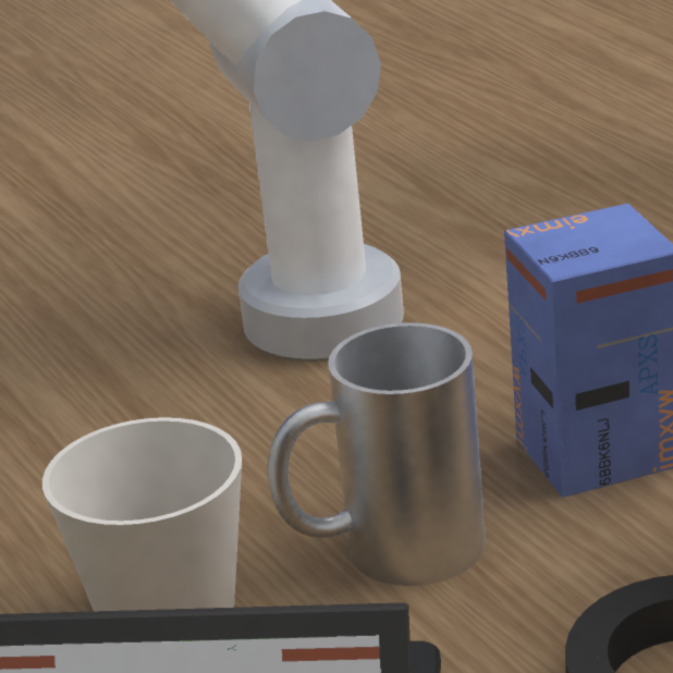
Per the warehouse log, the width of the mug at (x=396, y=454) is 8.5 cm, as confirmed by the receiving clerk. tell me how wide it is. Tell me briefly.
From what you told me, 8.5 cm.

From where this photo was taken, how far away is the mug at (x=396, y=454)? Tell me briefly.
80.8 cm from the camera.

